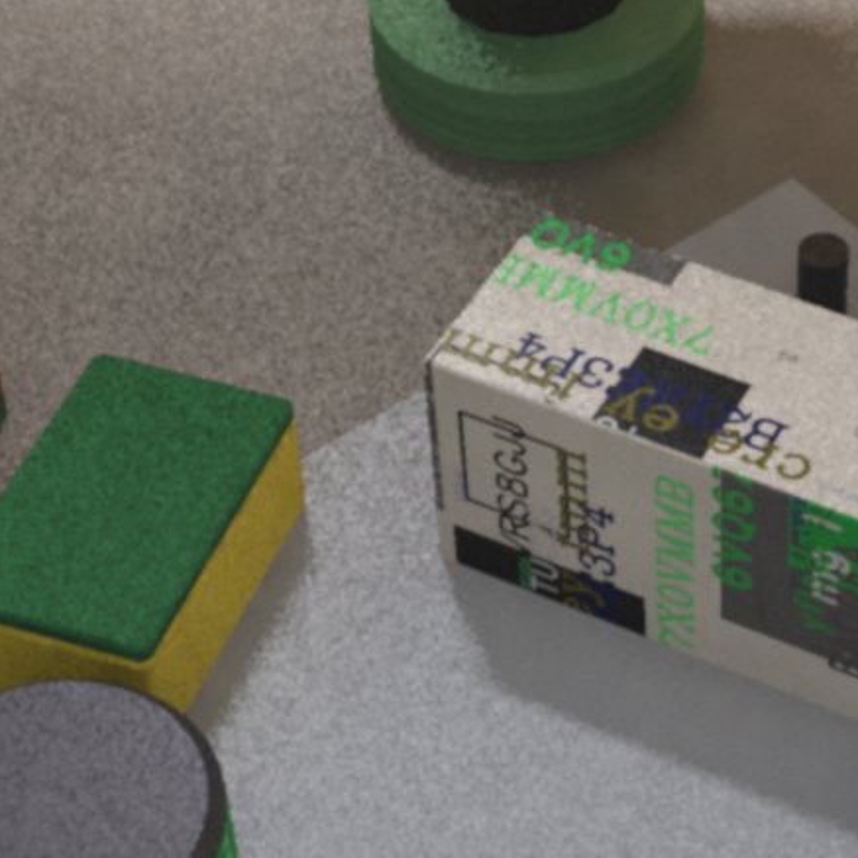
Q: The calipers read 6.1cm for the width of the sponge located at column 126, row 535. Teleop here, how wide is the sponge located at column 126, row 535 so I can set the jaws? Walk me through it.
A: Real size ≈ 6.1 cm (as stated)
So the width is 6.1 cm.
